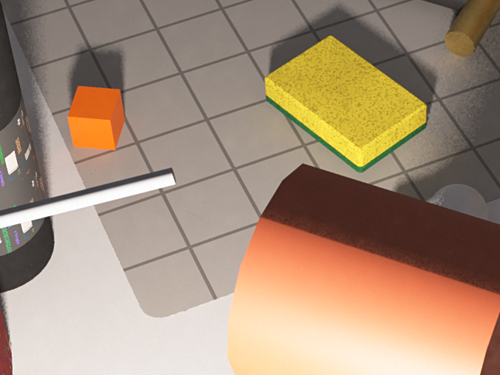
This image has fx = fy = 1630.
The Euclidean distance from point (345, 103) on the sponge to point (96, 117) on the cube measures 0.6 feet.
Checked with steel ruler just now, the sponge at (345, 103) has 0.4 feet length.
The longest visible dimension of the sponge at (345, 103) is 0.4 feet.
